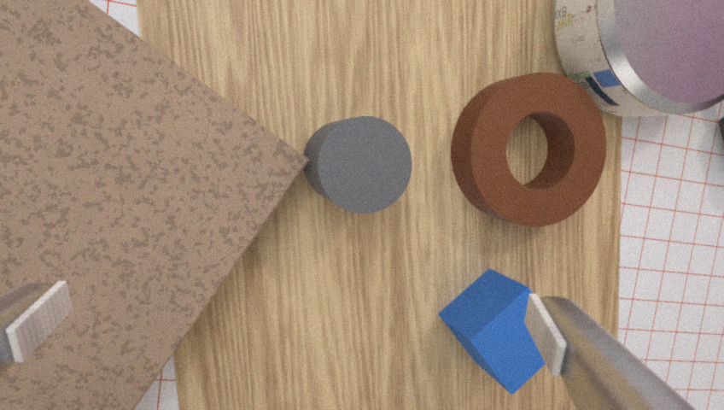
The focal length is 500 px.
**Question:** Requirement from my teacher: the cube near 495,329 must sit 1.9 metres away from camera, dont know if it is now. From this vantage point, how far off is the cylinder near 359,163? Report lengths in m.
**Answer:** about 0.169 metres

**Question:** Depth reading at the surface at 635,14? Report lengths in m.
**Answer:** about 0.191 metres

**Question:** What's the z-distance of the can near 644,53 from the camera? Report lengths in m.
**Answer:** about 0.194 metres

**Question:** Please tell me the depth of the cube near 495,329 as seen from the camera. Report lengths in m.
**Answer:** about 0.196 metres

